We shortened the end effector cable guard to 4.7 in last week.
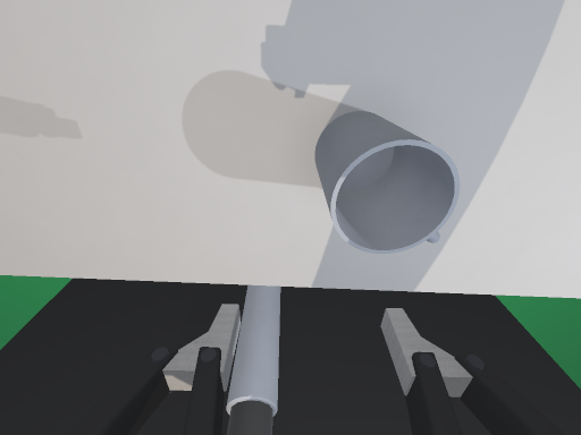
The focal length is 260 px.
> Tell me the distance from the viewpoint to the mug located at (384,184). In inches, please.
9.8
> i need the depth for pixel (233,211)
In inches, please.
11.1
